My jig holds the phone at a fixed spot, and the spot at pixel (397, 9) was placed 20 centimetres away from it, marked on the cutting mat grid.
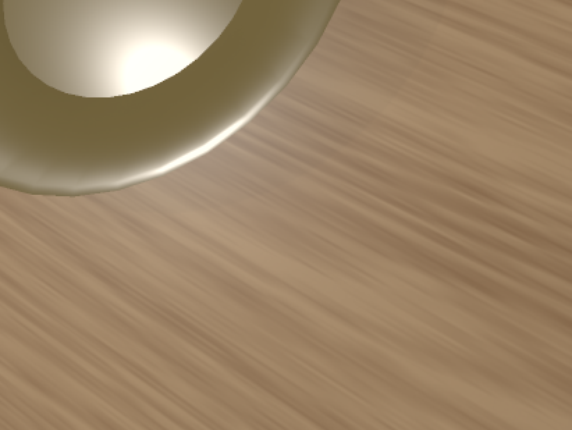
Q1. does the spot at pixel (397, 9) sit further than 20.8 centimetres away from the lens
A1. no

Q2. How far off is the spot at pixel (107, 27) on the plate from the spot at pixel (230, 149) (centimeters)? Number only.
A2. 5.2

